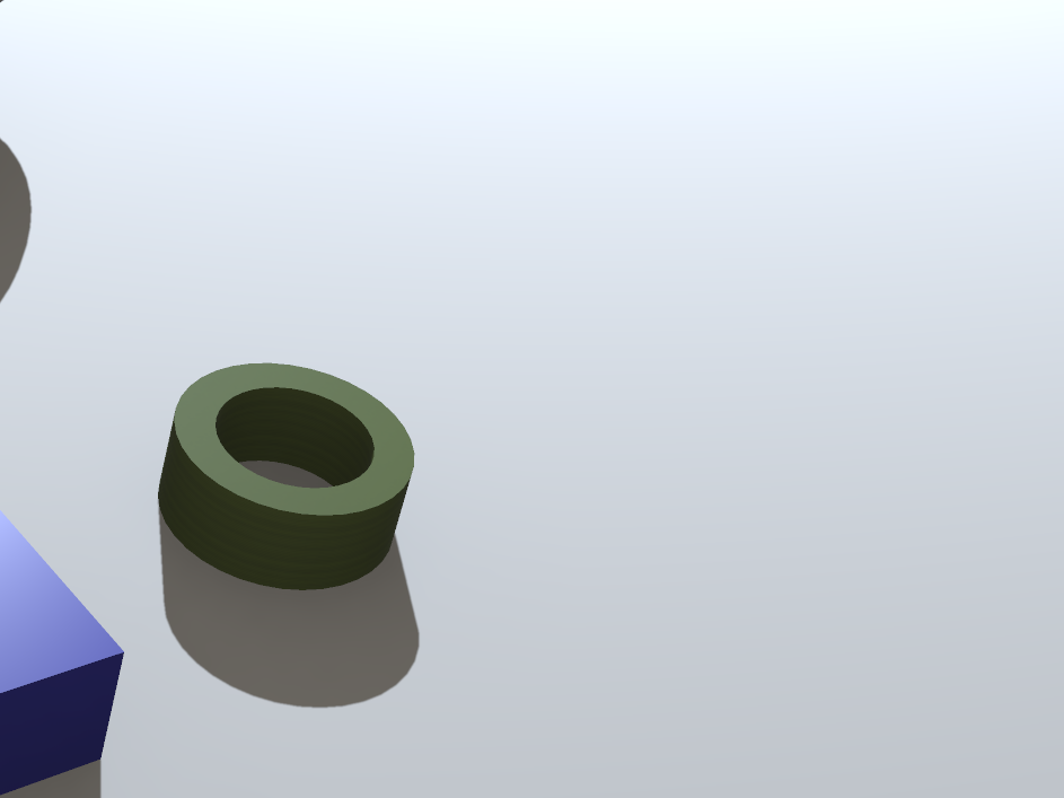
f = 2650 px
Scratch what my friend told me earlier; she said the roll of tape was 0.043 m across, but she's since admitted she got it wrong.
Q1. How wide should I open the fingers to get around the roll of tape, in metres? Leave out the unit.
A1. 0.047

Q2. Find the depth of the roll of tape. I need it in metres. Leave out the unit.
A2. 0.504

